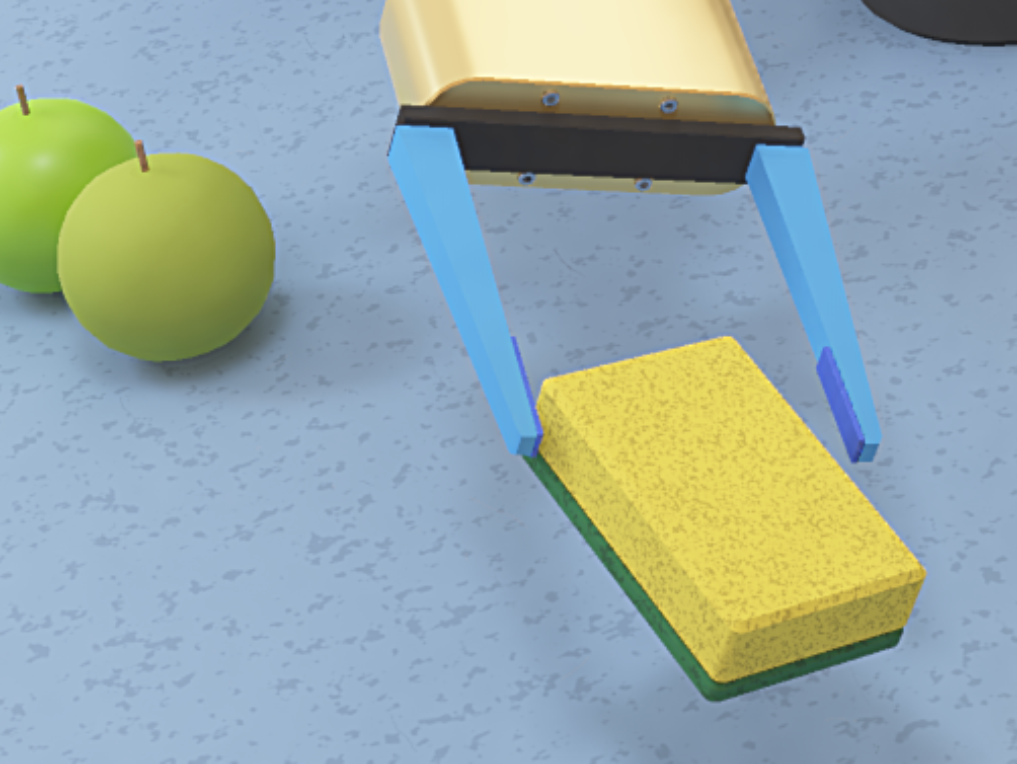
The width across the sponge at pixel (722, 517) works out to 0.062 meters.
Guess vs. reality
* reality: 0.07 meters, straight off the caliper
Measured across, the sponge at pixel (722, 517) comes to 0.07 meters.
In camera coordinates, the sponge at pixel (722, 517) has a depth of 0.987 meters.
